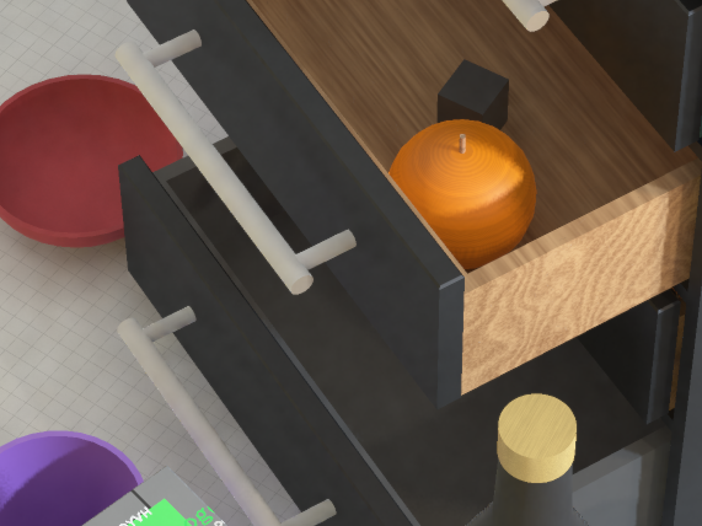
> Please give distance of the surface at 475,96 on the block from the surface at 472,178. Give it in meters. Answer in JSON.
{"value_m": 0.07}
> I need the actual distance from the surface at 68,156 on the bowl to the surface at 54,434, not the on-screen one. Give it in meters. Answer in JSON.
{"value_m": 0.24}
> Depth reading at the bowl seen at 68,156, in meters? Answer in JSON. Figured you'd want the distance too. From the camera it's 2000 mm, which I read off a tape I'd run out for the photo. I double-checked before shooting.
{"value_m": 2}
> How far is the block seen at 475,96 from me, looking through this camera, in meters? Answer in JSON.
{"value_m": 1.7}
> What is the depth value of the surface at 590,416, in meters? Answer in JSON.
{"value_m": 1.88}
